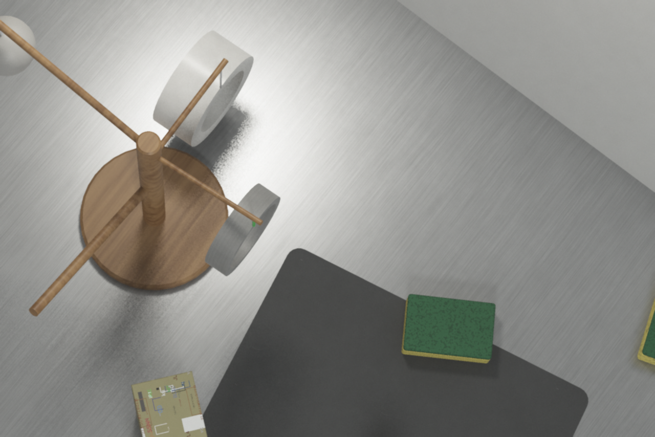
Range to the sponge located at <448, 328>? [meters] 2.07 meters from the camera.
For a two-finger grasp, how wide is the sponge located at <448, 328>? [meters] The sponge located at <448, 328>: about 0.06 meters.
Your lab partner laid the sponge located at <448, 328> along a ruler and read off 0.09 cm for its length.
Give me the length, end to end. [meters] About 0.09 meters, going by the photo. Is 0.09 cm a typo?
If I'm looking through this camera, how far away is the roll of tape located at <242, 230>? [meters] It's roughly 1.86 meters from the lens.
